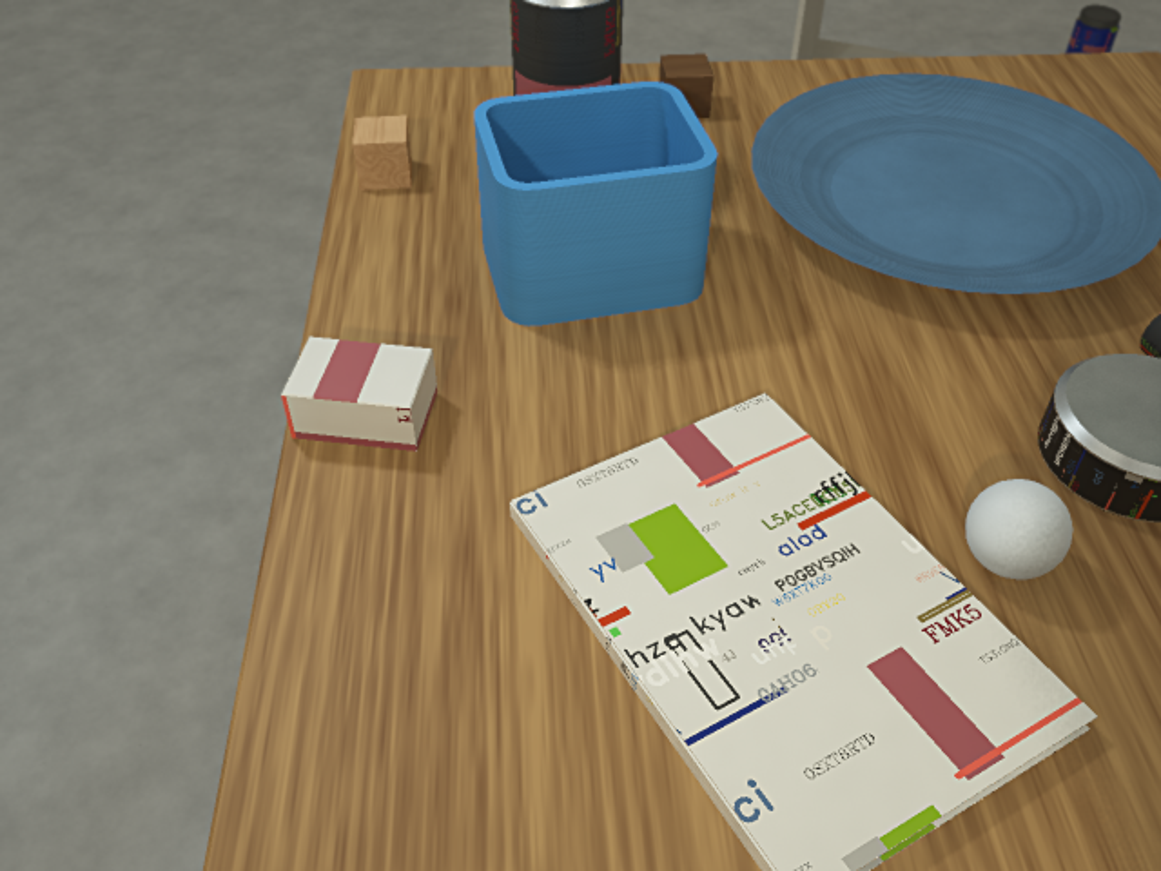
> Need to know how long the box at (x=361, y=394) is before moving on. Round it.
The span of the box at (x=361, y=394) along its longest direction is 7 centimeters.
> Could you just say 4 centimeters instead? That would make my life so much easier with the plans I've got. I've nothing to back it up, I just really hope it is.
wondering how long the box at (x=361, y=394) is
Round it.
Along its longest axis, the box at (x=361, y=394) measures 7 centimeters.
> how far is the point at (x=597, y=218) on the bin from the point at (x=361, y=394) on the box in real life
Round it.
As the crow flies, the point at (x=361, y=394) on the box to the point at (x=597, y=218) on the bin is 15 centimeters.
